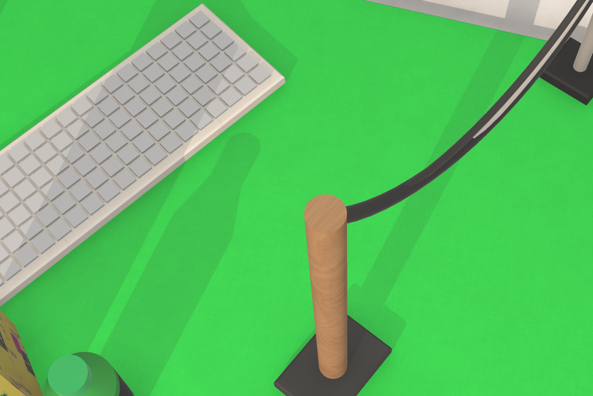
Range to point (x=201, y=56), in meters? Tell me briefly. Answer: The camera sees point (x=201, y=56) at a depth of 0.939 m.
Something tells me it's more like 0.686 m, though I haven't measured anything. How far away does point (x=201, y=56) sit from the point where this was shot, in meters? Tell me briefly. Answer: The scene depth at point (x=201, y=56) is 0.939 m.
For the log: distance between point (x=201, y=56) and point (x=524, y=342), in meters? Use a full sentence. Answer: The vector from point (x=201, y=56) to point (x=524, y=342) has a length of 0.422 m.
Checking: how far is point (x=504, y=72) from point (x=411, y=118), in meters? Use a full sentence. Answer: Measured point to point, point (x=504, y=72) and point (x=411, y=118) are 0.109 m apart.
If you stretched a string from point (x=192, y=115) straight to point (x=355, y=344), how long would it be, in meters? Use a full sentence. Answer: The direct distance between point (x=192, y=115) and point (x=355, y=344) works out to 0.281 m.
